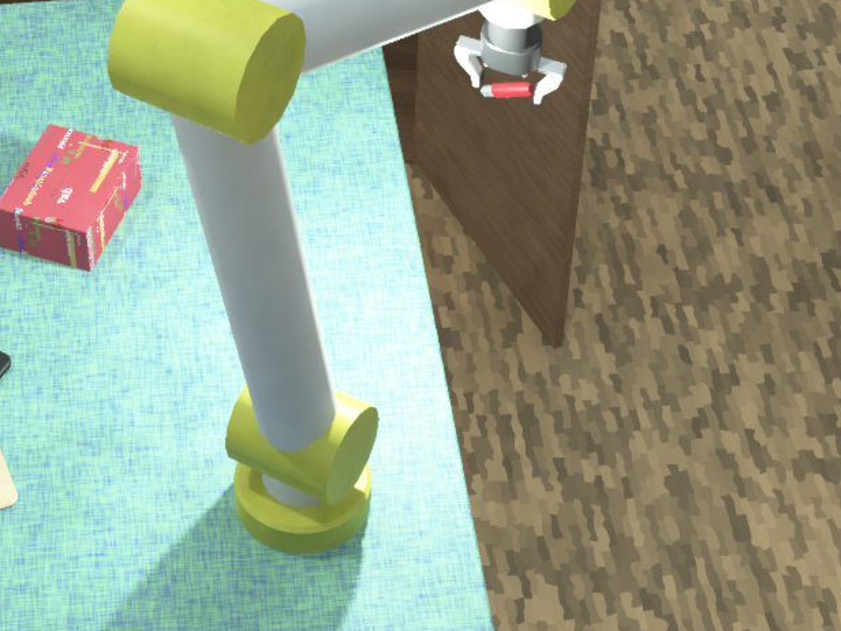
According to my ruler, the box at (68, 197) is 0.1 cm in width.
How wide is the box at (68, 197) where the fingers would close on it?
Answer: I think there's been a mix-up: it looks like 0.1 meters, not 0.1 cm.
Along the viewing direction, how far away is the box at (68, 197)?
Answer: 2.2 meters
